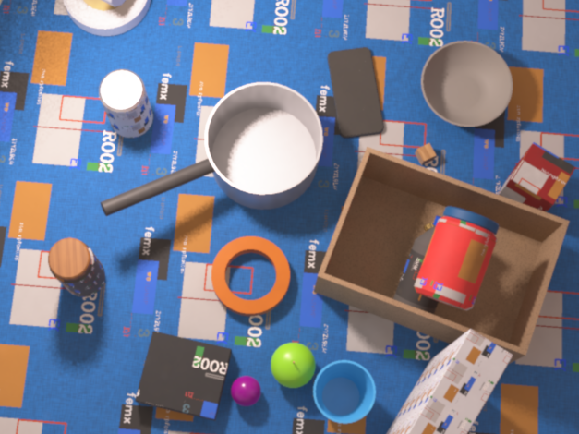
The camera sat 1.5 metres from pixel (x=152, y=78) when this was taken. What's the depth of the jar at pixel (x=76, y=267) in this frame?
1.31 metres.
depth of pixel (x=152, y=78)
1.5 metres.
